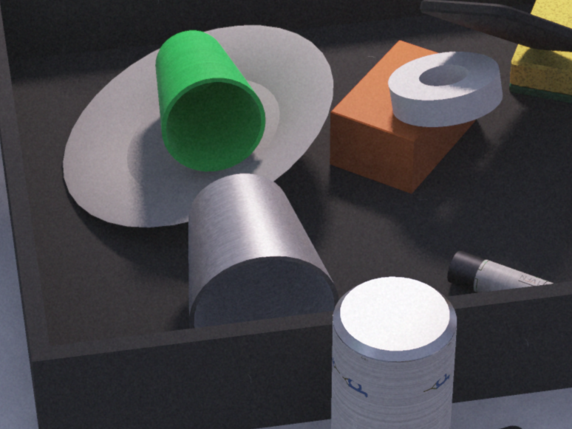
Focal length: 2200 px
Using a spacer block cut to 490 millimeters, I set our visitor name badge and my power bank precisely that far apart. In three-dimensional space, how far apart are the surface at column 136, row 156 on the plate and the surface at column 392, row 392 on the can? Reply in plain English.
In the real scene, the surface at column 136, row 156 on the plate and the surface at column 392, row 392 on the can are separated by 359 millimeters, point to point.
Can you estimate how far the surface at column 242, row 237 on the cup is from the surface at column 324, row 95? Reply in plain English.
The straight-line distance between the surface at column 242, row 237 on the cup and the surface at column 324, row 95 is 177 millimeters.
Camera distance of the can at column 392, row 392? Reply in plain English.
The can at column 392, row 392 has a depth from the camera of 1162 millimeters.
